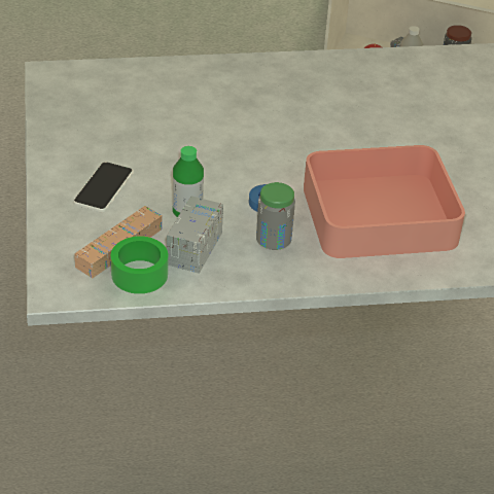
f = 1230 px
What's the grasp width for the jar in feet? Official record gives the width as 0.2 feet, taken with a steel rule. 0.2 feet
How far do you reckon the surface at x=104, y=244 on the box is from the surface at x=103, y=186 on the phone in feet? 0.6 feet
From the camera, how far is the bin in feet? 7.4 feet
